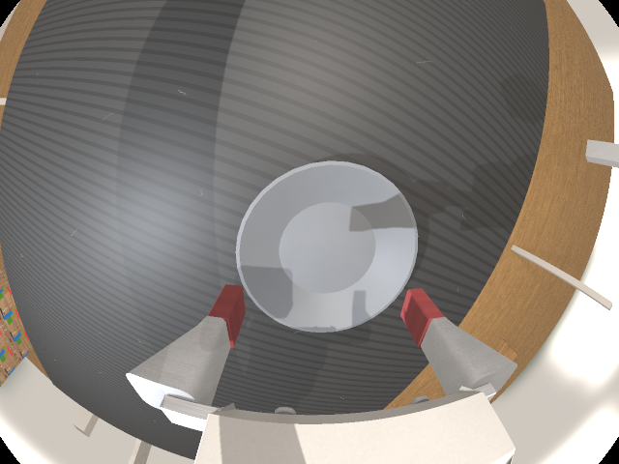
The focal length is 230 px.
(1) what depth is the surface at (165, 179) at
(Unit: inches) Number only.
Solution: 6.9
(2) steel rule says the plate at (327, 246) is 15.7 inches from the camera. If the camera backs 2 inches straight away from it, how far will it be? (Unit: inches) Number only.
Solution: 17.7
